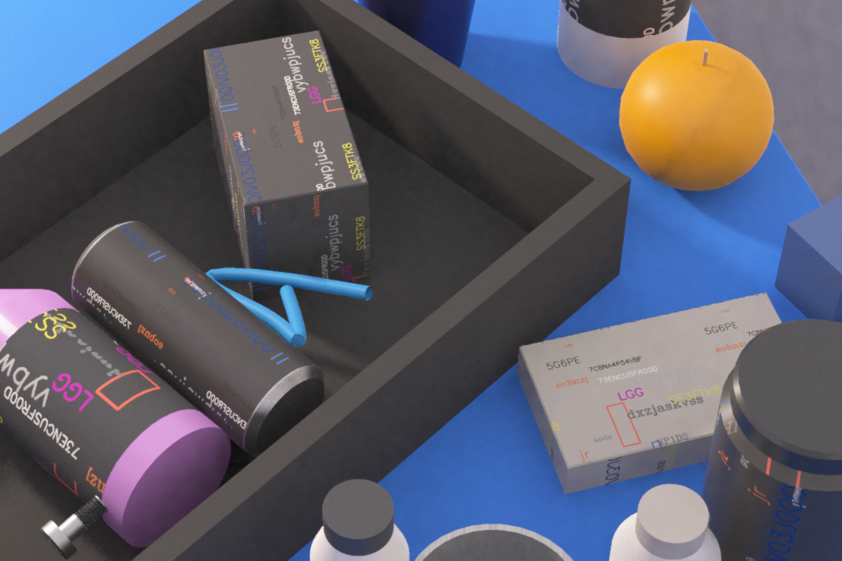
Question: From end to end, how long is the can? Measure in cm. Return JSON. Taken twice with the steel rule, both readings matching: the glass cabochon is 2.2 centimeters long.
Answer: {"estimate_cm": 13.7}

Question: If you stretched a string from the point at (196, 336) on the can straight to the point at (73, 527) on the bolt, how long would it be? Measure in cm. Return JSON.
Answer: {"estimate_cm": 10.7}

